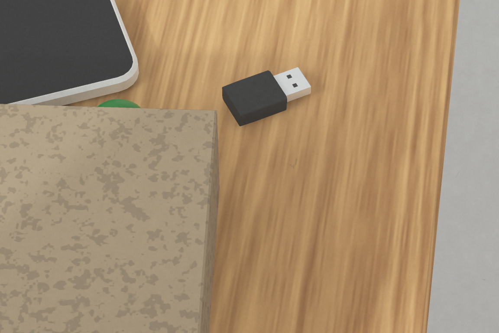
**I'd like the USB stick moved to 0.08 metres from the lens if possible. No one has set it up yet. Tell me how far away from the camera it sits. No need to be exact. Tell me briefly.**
I'd say 0.68 metres.

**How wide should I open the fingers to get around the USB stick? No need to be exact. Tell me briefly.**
Somewhere near 0.02 metres.

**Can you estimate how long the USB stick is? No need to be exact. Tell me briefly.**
Around 0.03 metres long.

